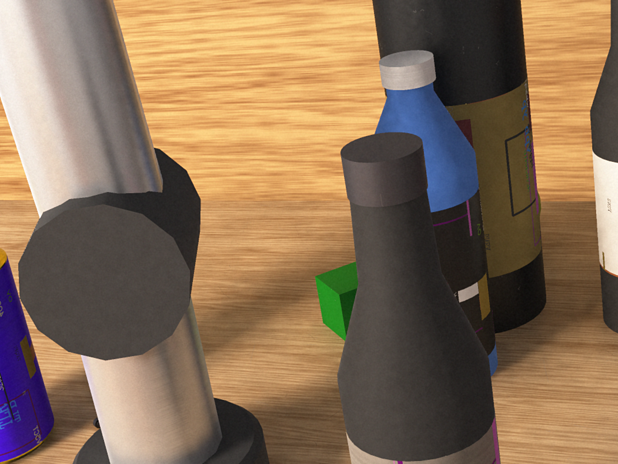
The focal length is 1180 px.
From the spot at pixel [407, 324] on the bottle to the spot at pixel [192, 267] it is 15.9 centimeters.
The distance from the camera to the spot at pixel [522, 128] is 71.4 centimeters.
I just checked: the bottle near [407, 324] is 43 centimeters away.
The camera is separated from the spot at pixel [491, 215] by 71.2 centimeters.
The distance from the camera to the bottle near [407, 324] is 43 centimeters.
